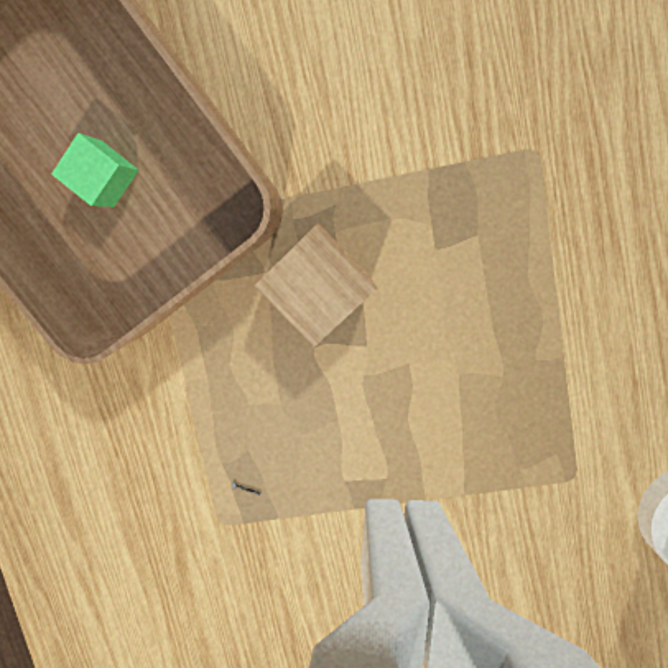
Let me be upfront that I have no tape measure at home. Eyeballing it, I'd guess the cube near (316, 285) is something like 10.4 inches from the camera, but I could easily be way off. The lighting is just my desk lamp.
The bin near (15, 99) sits 14.2 inches from the camera.
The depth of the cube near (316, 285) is 13.2 inches.
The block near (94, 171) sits 13.3 inches from the camera.
